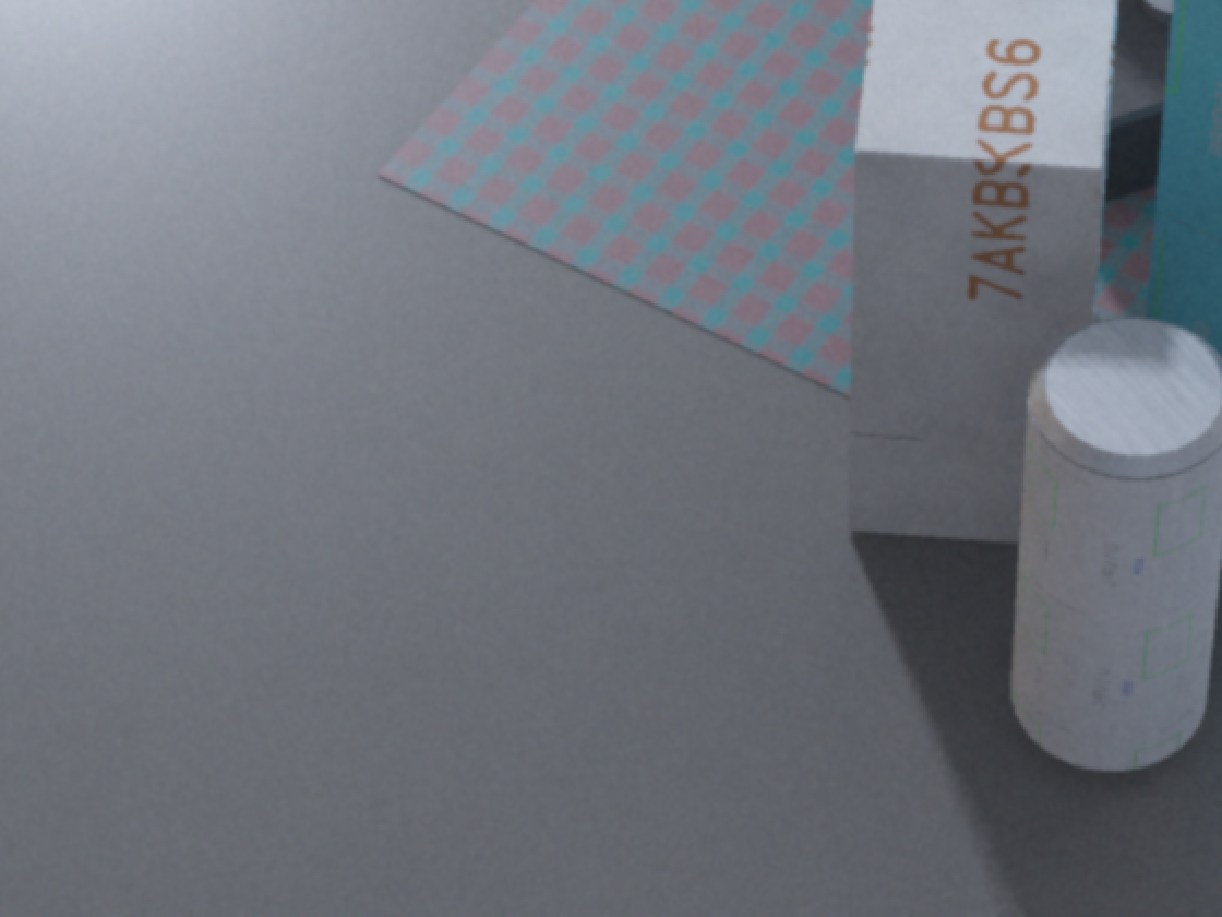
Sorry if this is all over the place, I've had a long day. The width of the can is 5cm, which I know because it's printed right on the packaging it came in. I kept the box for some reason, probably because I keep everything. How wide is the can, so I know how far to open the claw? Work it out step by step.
Physical span: about 5.0 cm (from the question)
No estimate is needed, so the answer is 5.0 cm.
